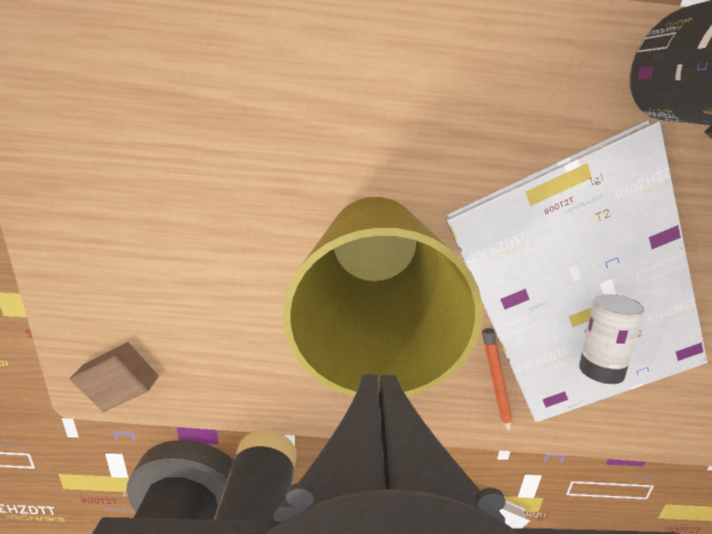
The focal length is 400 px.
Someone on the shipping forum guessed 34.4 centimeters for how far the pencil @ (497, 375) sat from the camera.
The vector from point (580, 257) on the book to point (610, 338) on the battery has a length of 5.1 centimeters.
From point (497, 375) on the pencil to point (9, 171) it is 33.3 centimeters.
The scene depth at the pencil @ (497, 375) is 28.1 centimeters.
